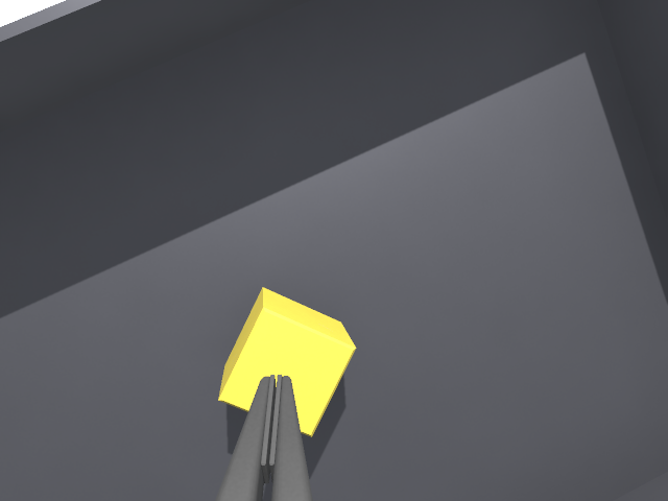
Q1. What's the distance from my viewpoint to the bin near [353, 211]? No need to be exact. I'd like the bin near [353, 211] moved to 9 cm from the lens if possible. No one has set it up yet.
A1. ~16 cm

